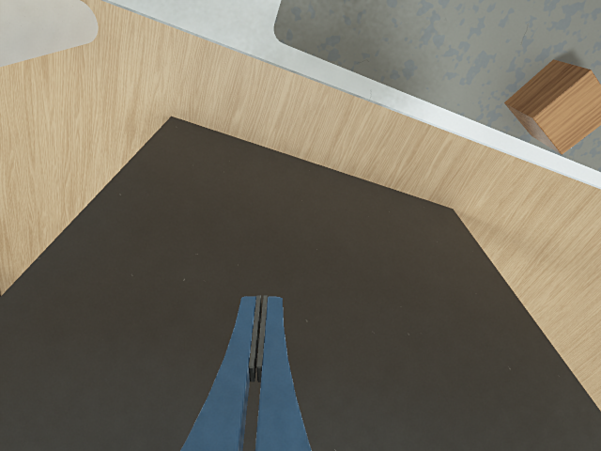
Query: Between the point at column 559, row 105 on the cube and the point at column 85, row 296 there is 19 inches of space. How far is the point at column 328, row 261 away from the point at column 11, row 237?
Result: ~41 inches
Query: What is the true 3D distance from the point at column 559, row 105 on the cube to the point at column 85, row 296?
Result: 19 inches
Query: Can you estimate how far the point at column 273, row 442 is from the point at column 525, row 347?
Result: ~27 inches
